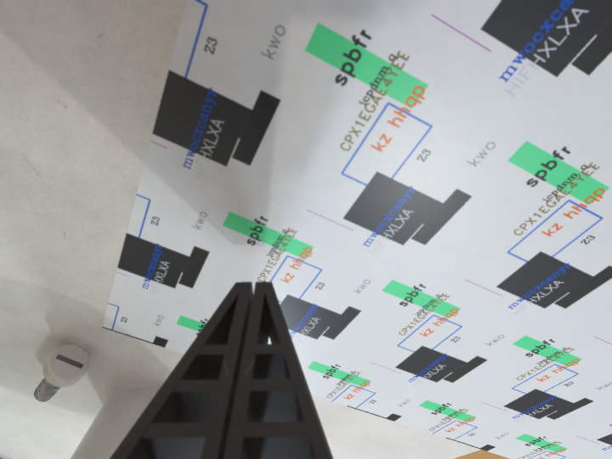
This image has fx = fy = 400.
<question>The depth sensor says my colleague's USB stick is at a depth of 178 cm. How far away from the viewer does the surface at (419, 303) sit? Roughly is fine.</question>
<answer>Maybe 13 cm.</answer>
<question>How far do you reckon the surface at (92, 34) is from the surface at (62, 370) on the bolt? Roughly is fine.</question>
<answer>They're about 13 cm apart.</answer>
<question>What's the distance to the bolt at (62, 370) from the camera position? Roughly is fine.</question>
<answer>Around 16 cm.</answer>
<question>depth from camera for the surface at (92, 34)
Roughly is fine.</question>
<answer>Around 9 cm.</answer>
